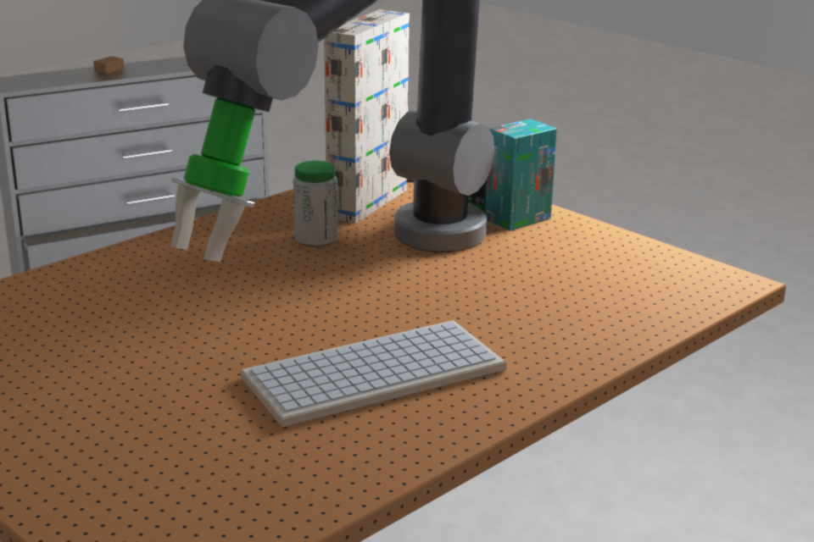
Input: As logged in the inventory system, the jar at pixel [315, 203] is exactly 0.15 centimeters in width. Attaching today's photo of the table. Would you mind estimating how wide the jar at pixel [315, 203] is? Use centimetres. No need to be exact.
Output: Roughly 6 centimeters. The 0.15 centimeters figure must have the wrong number or unit.
